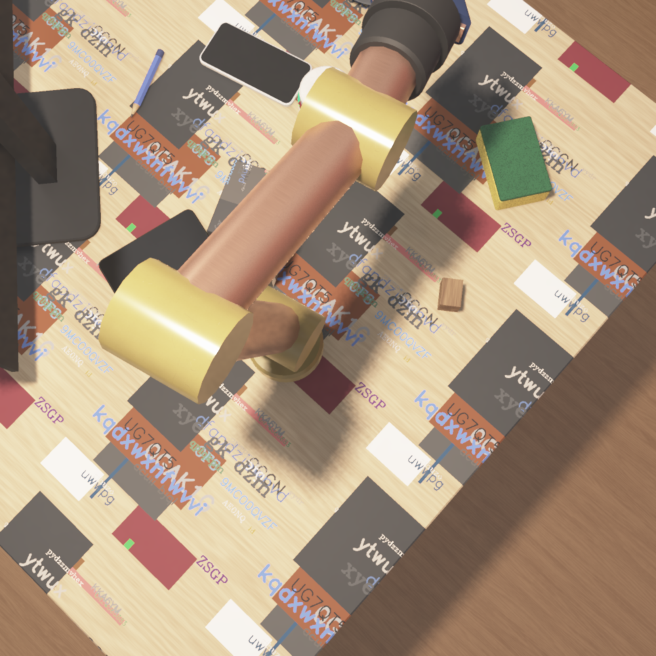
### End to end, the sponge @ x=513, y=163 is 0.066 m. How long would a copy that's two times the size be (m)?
That comes to 0.132 m.

